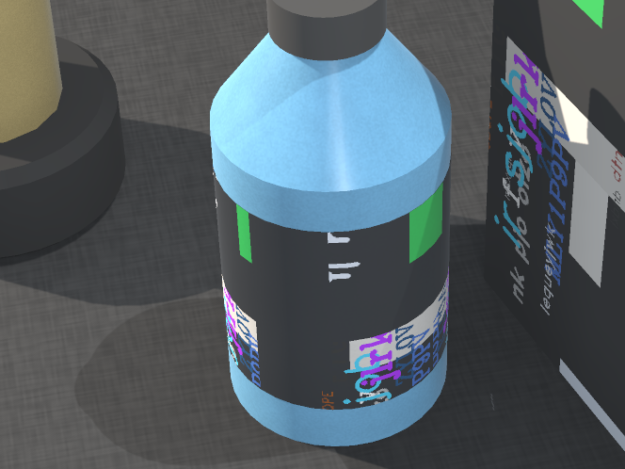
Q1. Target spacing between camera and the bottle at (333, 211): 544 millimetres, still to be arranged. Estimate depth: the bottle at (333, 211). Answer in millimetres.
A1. 499

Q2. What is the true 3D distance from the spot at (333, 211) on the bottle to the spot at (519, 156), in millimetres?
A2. 77

